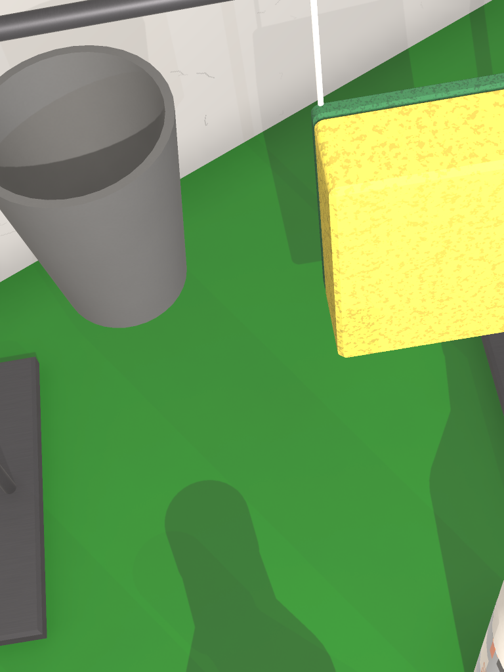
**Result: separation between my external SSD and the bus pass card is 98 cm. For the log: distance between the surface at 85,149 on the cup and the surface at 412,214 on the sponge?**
roughly 11.7 cm

